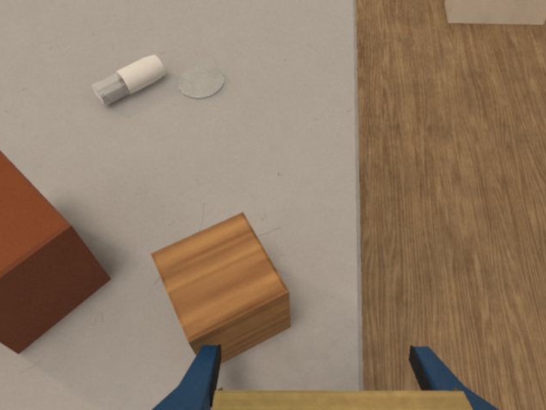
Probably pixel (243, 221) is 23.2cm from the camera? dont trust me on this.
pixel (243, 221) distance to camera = 18.3cm
